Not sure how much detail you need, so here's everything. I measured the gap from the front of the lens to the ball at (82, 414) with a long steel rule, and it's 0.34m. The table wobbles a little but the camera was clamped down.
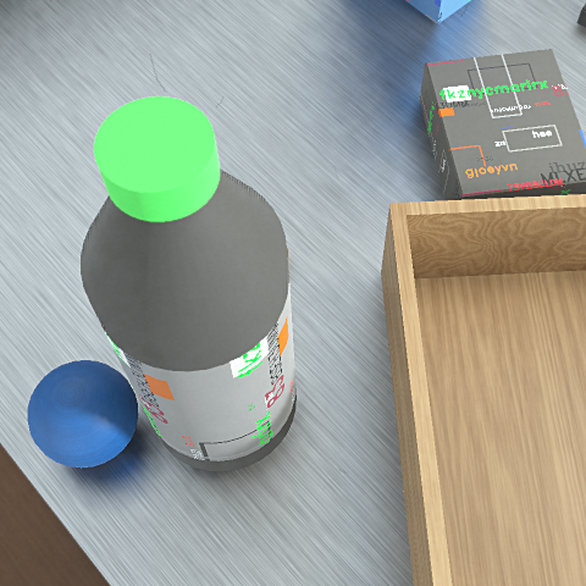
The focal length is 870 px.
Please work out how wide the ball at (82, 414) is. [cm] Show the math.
Depth ≈ 34.0 cm (as stated)
Opposite edges: (27, 413), (137, 413)
Size in pixels = 137 − 27 = 110 px
Physical size = depth × size in pixels ÷ focal length = 34.0 × 110 ÷ 870 = 4.3 cm
